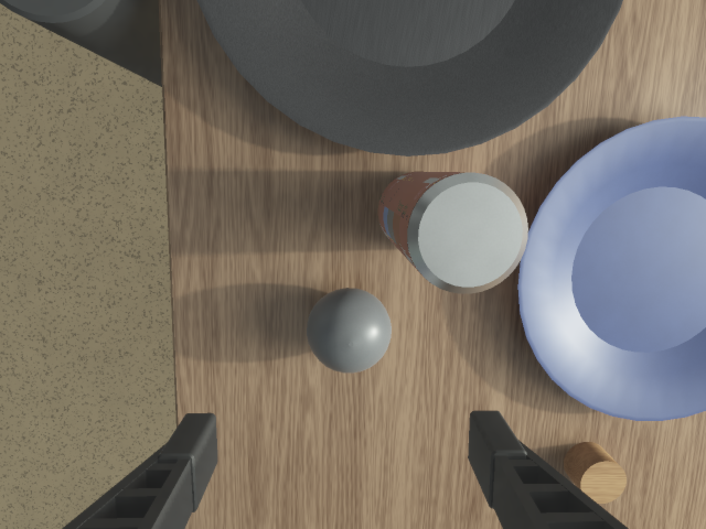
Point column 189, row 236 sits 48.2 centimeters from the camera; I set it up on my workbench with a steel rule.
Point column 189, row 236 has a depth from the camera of 48.2 centimeters.
